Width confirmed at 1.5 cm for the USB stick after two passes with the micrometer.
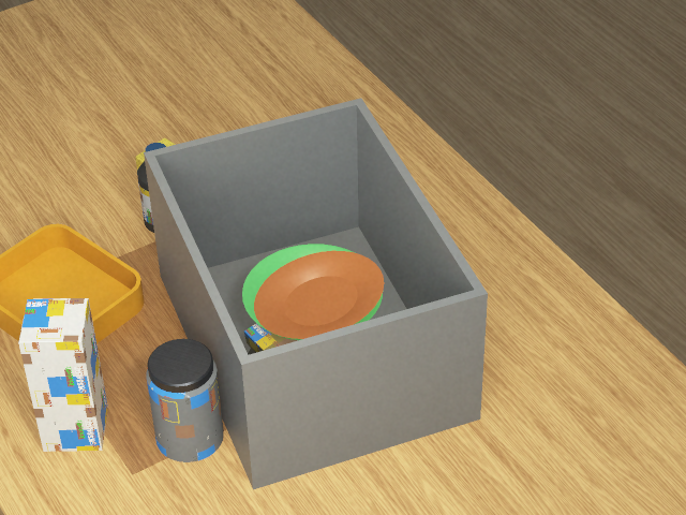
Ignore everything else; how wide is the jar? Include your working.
Depth ≈ 191.1 cm
Opposite edges: (151, 405), (219, 395)
Span in the image = √((219 - 151)² + (405 - 395)²) = 69 px
Focal length ≈ 1610 px
Physical span = depth · span in the image / focal length = 191.1 · 69 / 1610 = 8.2 cm
